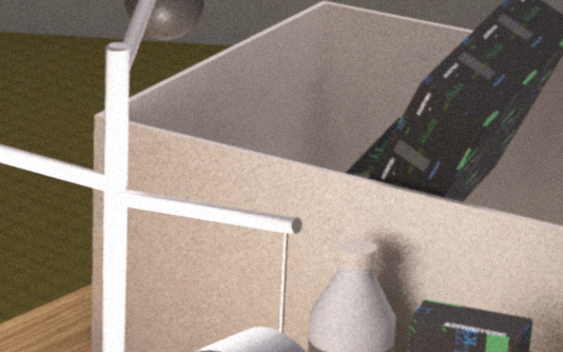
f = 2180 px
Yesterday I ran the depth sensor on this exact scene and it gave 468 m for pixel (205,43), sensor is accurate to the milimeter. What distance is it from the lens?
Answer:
Roughly 468 centimetres. The 468 m figure must have the wrong number or unit.
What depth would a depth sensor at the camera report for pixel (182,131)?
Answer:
194 centimetres.
